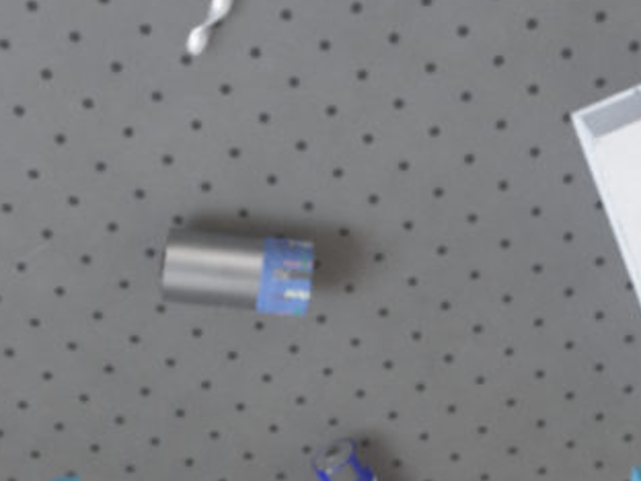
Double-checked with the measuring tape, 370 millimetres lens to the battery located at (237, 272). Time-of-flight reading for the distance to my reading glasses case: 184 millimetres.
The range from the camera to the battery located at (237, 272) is 370 millimetres.
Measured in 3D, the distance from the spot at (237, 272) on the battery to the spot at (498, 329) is 107 millimetres.
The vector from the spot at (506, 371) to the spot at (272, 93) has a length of 143 millimetres.
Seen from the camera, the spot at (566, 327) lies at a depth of 413 millimetres.
